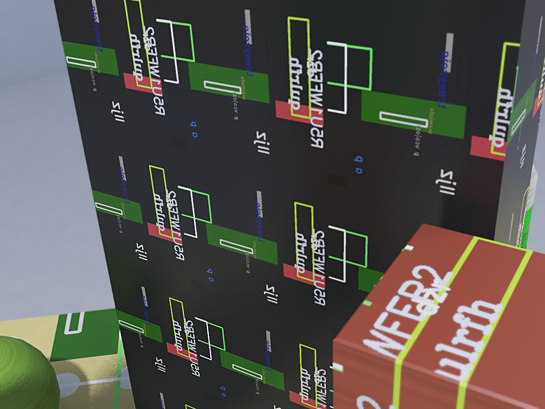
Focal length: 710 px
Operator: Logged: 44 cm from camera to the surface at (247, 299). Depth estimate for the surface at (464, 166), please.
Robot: ~32 cm
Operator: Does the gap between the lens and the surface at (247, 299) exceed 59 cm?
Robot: Nope
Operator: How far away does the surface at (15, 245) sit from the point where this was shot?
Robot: ~280 cm
